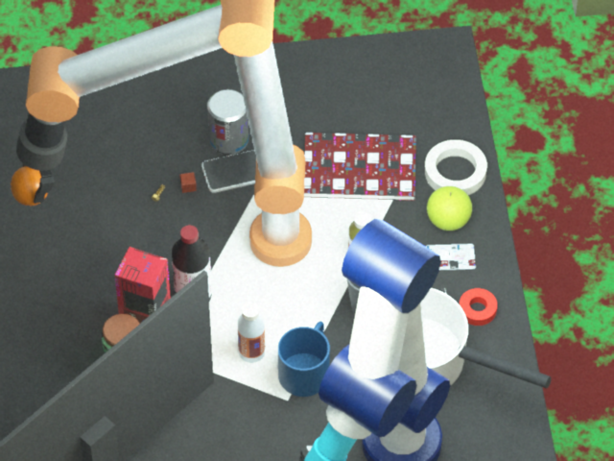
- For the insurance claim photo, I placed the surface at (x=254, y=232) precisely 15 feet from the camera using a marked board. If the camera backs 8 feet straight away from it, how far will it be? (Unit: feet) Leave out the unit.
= 23
